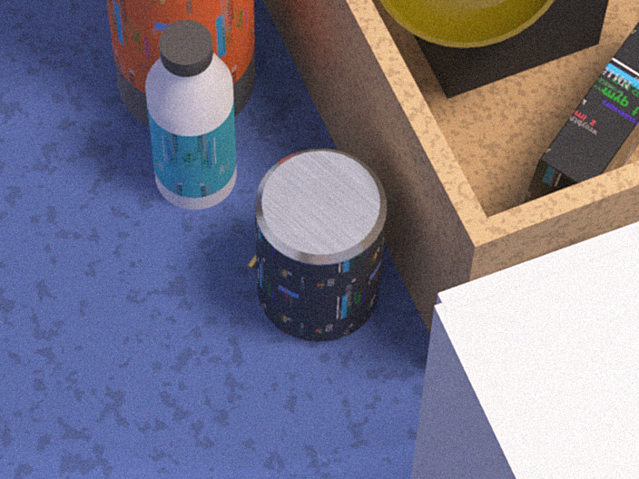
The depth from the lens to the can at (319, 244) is 1177 millimeters.
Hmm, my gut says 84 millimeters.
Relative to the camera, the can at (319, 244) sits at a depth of 1177 millimeters.
